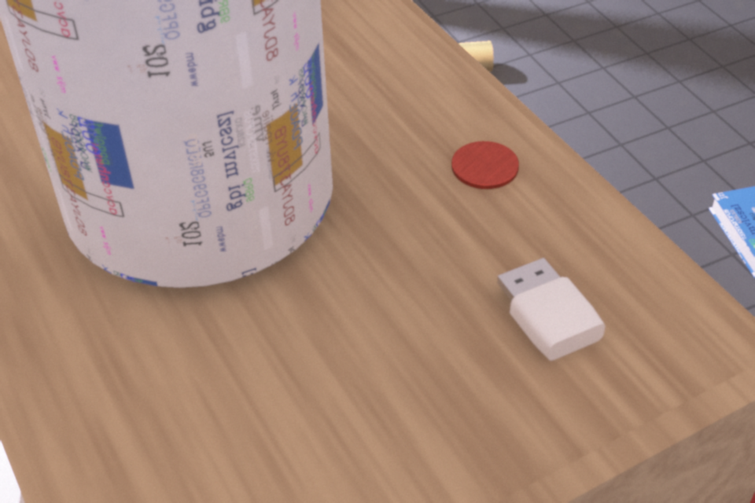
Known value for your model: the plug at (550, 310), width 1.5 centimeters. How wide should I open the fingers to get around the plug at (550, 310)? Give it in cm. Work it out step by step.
Physical size ~ 1.5 cm (as stated)
Answer: 1.5 cm
